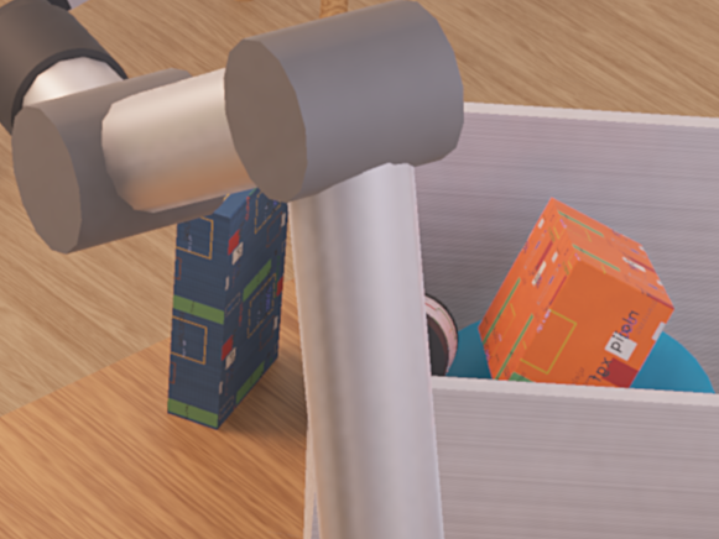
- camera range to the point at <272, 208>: 241 cm.
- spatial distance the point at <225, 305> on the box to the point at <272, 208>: 7 cm.
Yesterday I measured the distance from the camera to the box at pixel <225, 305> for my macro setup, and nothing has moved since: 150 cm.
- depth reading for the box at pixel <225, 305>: 150 cm.
